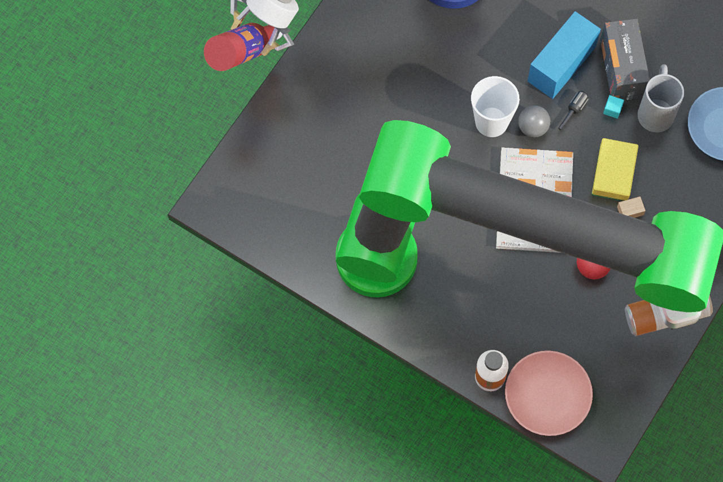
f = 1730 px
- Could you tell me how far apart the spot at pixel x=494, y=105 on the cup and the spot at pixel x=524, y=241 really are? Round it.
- About 0.3 m
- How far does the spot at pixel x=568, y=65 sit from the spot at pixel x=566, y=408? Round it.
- About 0.6 m
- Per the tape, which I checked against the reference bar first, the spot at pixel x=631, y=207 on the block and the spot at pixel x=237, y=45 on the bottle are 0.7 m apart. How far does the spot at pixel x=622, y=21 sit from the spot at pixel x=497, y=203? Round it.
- About 0.7 m
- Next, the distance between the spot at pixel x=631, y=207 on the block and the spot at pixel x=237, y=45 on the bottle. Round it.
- 0.7 m
